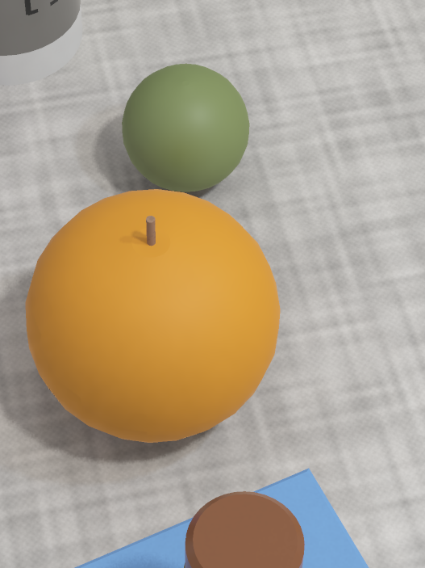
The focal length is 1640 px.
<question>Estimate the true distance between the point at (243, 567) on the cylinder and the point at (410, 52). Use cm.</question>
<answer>Roughly 35.5 cm</answer>
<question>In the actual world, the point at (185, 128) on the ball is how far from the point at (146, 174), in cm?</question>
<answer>Roughly 2.5 cm</answer>
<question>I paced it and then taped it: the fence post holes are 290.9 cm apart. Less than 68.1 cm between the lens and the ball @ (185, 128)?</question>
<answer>Yes</answer>
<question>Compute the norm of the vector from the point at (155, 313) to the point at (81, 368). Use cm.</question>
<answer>Roughly 2.7 cm</answer>
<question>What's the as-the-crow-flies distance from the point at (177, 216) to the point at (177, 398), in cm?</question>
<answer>Roughly 5.2 cm</answer>
